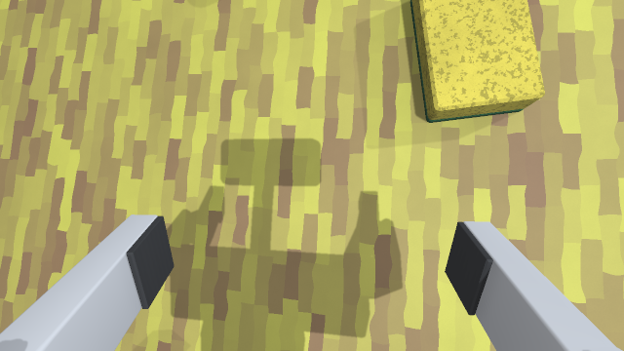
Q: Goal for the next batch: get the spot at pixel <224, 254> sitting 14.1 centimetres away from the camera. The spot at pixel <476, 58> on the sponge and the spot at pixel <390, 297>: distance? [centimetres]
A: 17.4
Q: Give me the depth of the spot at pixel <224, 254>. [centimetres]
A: 24.4
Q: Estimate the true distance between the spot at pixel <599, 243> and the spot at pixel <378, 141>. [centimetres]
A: 15.9
